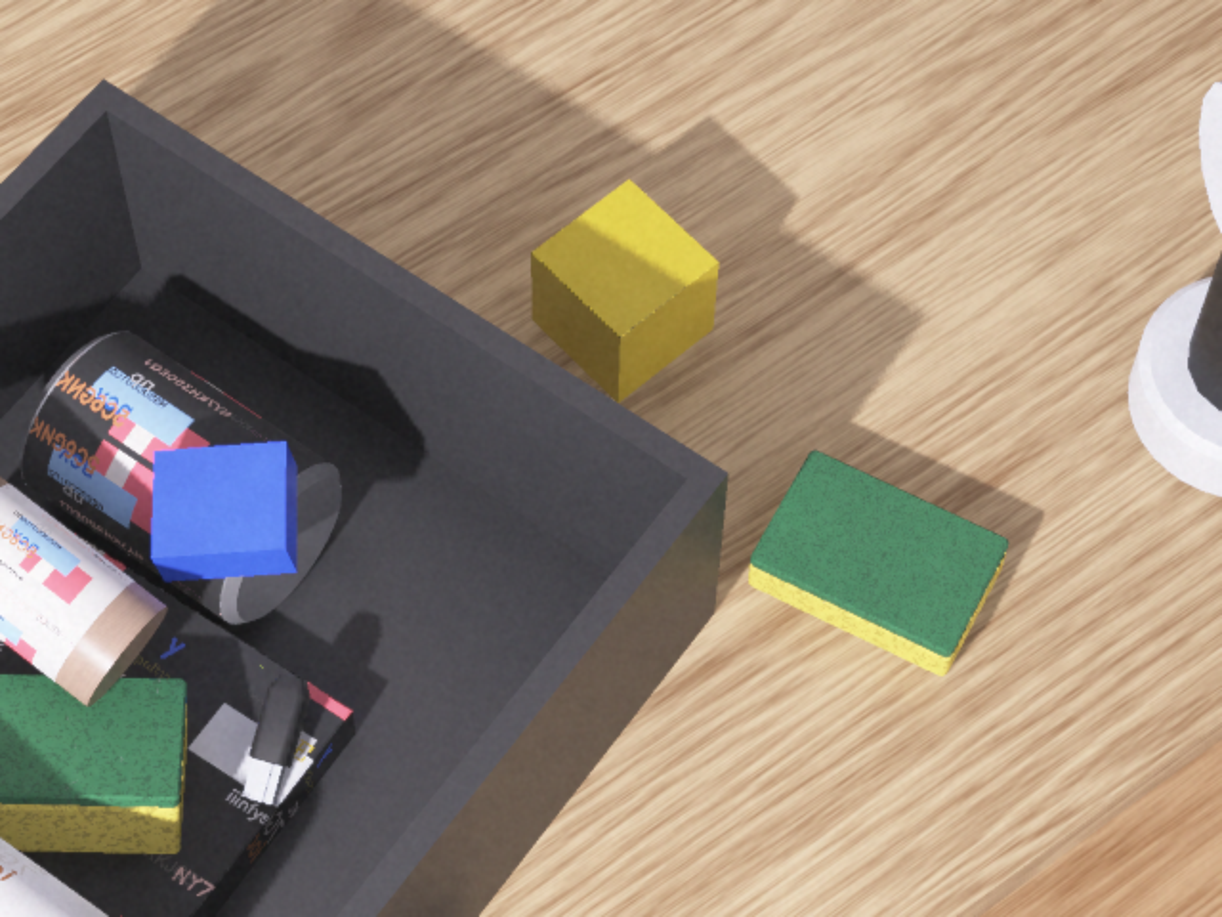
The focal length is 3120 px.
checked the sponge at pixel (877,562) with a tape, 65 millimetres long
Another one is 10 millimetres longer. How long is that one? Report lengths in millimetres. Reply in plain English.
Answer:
That would be 75 millimetres.
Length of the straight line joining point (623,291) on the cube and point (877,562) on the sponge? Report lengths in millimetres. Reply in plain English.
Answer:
Going straight from point (623,291) on the cube to point (877,562) on the sponge covers 109 millimetres.
